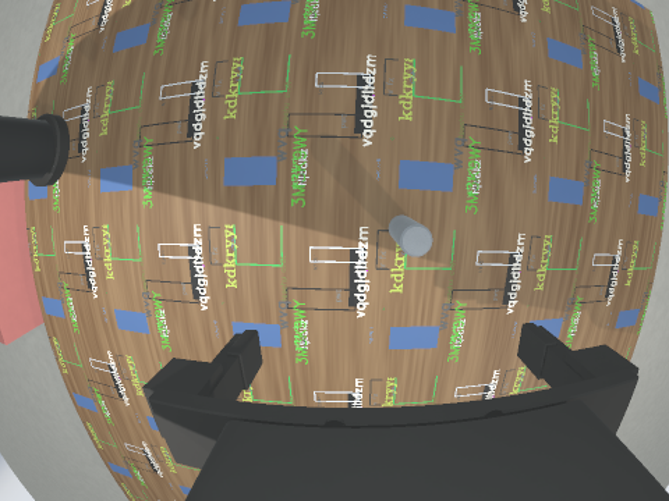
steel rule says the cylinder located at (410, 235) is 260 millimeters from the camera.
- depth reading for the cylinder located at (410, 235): 260 millimeters
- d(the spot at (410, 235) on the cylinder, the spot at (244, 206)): 186 millimeters
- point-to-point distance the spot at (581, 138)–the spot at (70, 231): 721 millimeters
